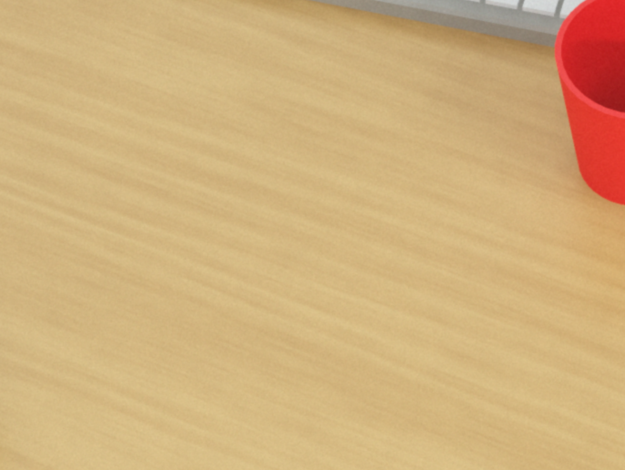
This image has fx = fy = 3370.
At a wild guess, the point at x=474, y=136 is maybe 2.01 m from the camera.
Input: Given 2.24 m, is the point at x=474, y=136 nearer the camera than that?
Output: yes
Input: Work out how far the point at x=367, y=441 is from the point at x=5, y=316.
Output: 0.19 m
